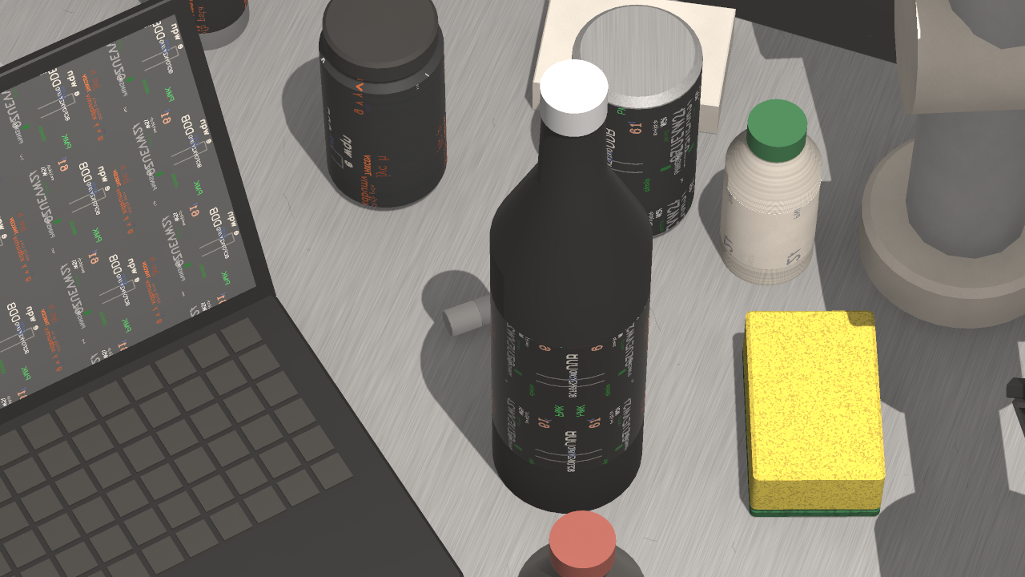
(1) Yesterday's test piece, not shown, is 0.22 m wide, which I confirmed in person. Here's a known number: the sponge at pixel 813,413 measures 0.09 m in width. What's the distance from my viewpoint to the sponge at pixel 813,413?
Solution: The camera is 2.49 m from the sponge at pixel 813,413.
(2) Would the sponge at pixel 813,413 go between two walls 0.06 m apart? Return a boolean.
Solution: False
